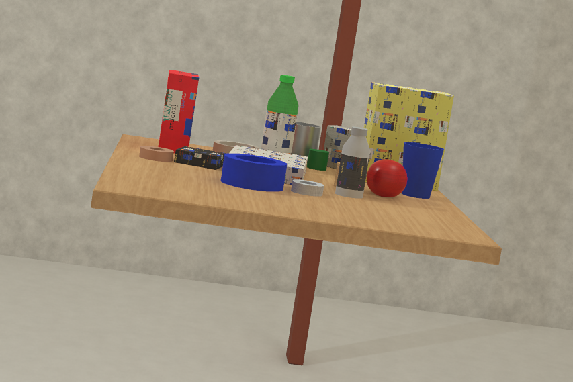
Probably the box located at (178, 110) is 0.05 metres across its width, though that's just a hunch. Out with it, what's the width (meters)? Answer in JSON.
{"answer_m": 0.06}
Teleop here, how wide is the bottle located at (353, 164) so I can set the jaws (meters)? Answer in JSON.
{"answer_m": 0.05}
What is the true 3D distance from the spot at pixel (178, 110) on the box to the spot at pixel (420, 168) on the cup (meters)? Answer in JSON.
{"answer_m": 0.5}
